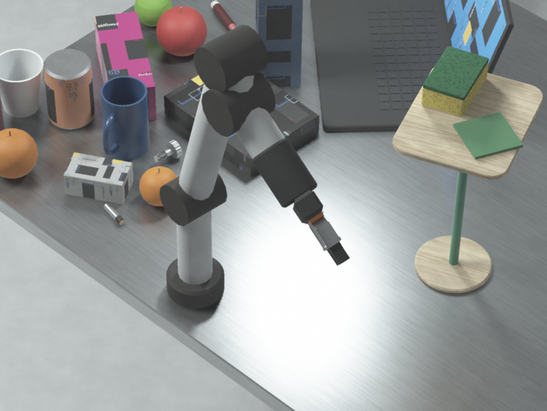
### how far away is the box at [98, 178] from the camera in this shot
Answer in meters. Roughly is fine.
2.9 m

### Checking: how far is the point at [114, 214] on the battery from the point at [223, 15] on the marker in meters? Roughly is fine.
0.5 m

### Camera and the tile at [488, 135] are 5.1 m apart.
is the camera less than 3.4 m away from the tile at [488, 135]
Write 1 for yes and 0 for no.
0

